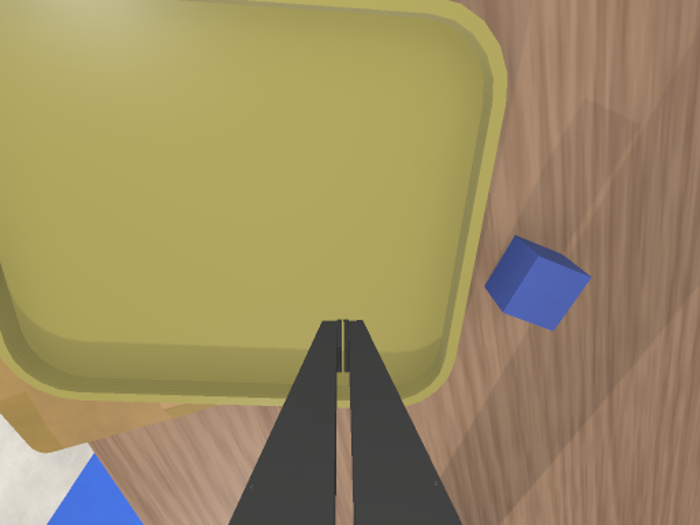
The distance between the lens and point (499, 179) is 25.6cm.
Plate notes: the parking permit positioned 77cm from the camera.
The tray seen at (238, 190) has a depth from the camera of 25.1cm.
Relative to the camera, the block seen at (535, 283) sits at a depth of 24.5cm.
